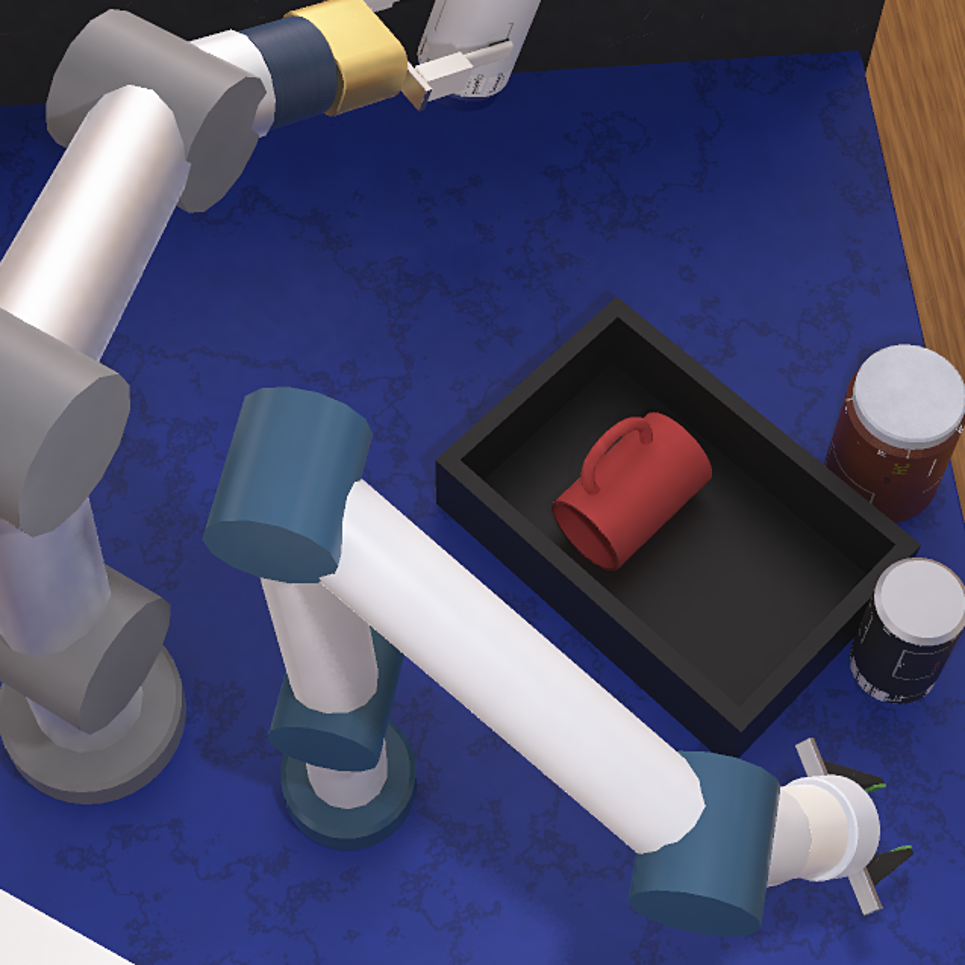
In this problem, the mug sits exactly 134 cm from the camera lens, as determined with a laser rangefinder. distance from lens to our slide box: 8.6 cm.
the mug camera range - 134 cm
